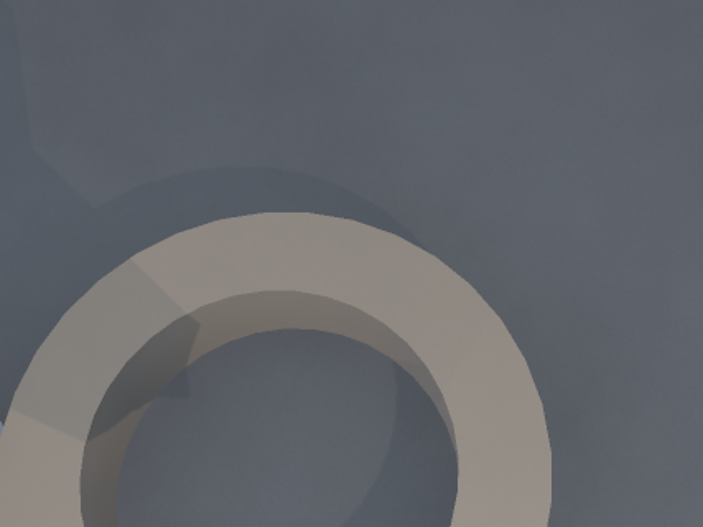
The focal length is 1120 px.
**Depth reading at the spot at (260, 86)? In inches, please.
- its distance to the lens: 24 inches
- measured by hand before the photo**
From what you told me, 24 inches.

